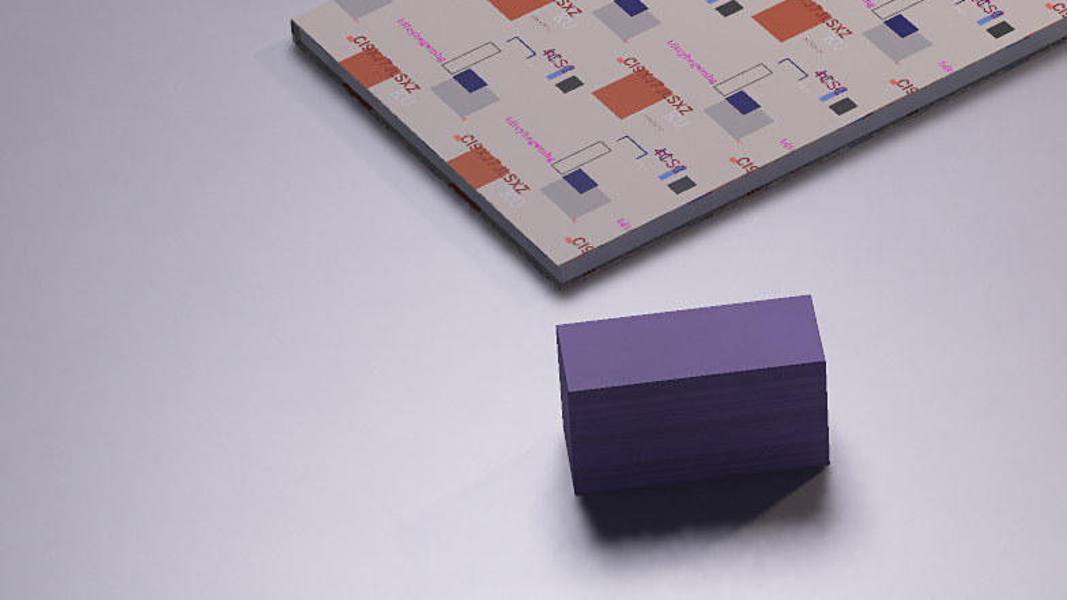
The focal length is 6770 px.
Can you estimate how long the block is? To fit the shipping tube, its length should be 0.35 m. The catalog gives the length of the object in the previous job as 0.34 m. Approximately 0.09 m.
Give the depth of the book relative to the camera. Approximately 2.42 m.
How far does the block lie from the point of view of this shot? Approximately 2.23 m.
